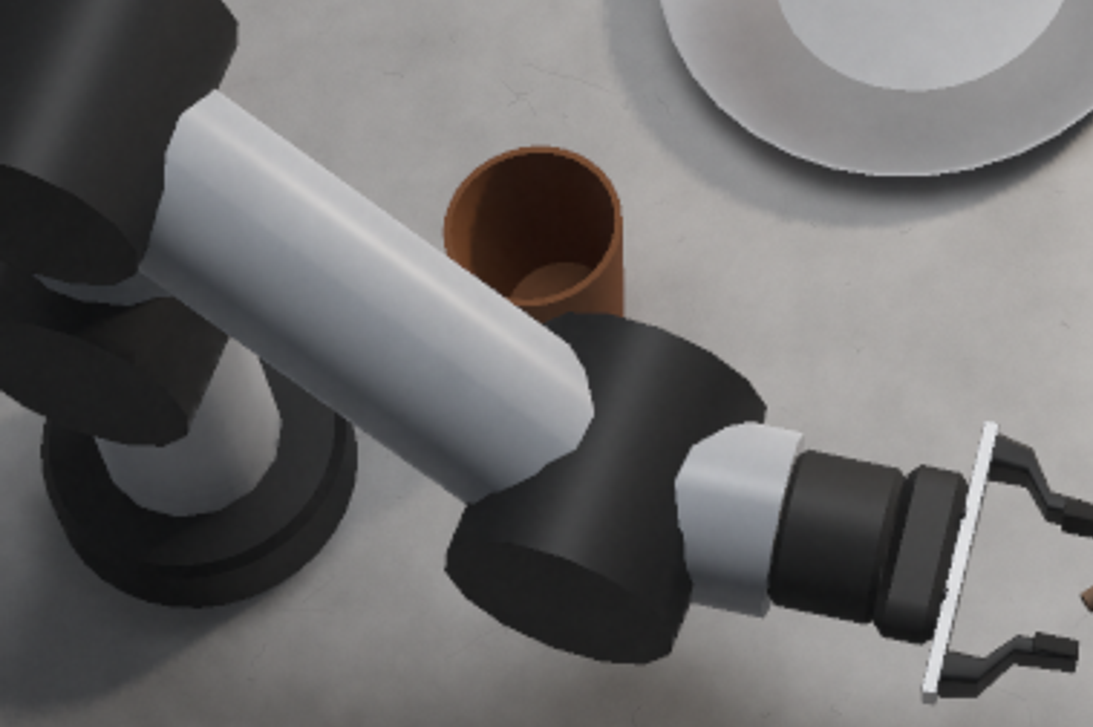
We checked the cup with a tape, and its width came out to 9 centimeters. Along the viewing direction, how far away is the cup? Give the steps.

Real size ≈ 9.0 cm (your figure)
Opposite edges: (445, 237), (621, 232)
Size in pixels = √((621 - 445)² + (237 - 232)²) = 176 px
Focal length ≈ 10850 px
Distance = focal length × real size / size in pixels = 10850 × 9.0 / 176 = 554.8 cm
